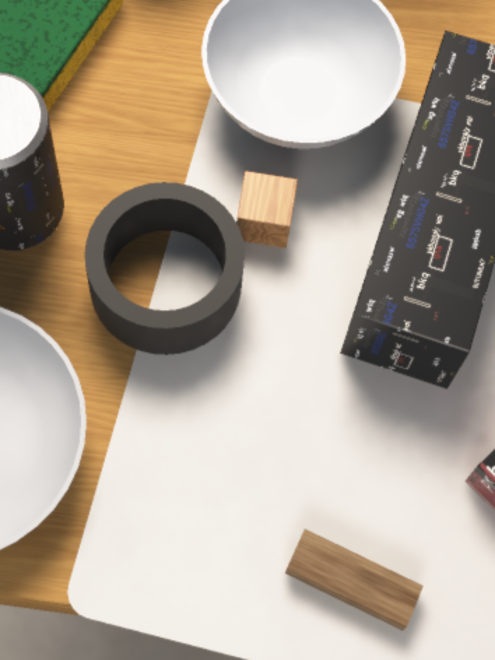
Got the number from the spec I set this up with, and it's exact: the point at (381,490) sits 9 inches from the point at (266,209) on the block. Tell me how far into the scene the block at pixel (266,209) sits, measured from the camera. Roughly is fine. 39 inches.
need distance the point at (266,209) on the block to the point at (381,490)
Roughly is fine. 9 inches.
